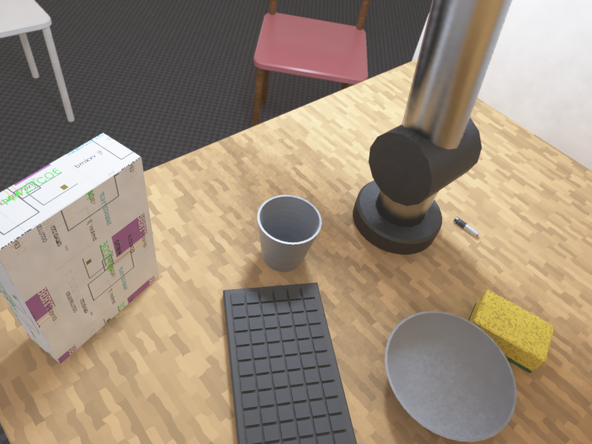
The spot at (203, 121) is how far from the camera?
218.9 centimeters
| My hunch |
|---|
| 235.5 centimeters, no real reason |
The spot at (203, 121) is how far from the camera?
218.9 centimeters
